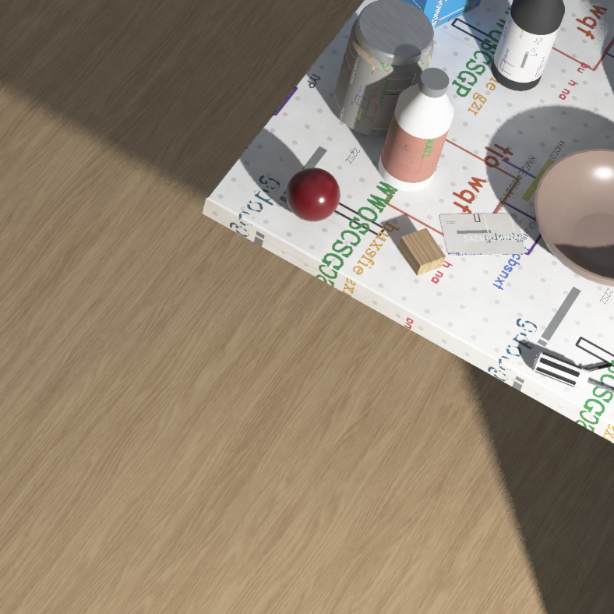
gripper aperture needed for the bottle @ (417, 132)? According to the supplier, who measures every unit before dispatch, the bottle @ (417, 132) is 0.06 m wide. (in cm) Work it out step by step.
Real size ≈ 6.0 cm (from the question)
Answer: 6.0 cm
